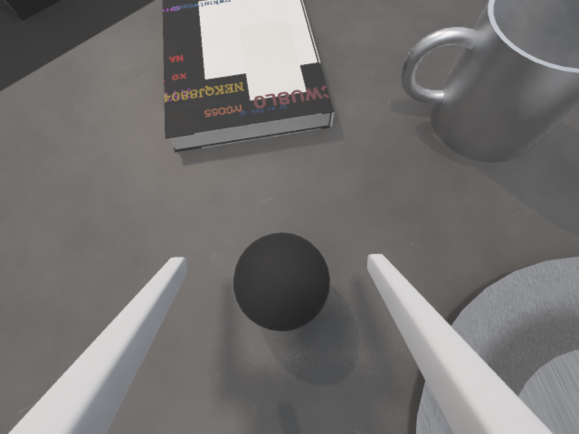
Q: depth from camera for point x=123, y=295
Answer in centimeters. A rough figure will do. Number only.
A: 21
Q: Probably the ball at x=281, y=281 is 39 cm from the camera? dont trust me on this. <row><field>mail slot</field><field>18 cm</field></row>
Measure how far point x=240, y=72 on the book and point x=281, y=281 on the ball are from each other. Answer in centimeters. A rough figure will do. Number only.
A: 19
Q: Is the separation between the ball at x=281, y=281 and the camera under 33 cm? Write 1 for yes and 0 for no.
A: 1
